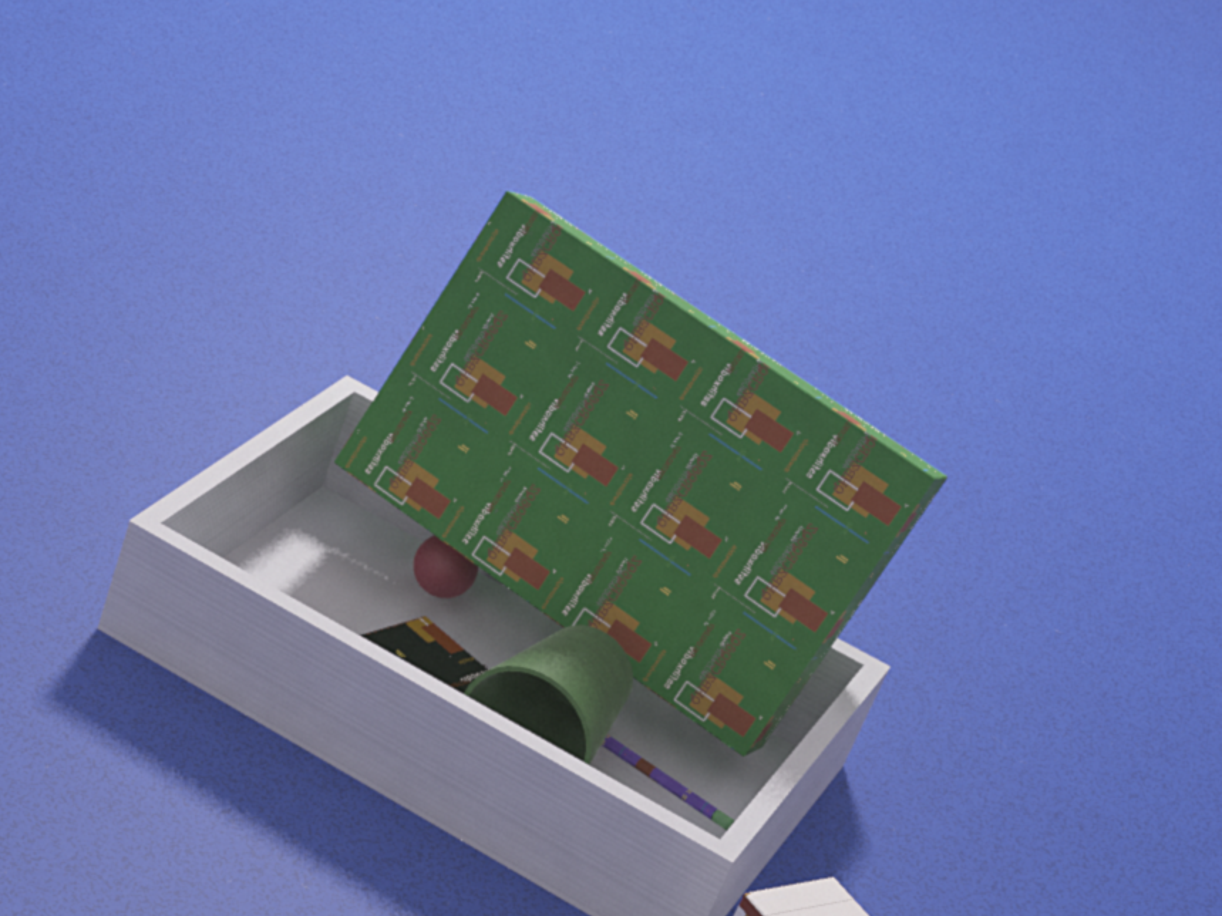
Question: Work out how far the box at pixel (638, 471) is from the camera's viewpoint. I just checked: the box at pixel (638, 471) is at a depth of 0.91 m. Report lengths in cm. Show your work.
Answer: Distance from the camera = 91.0 cm (given)
Answer: 91.0 cm
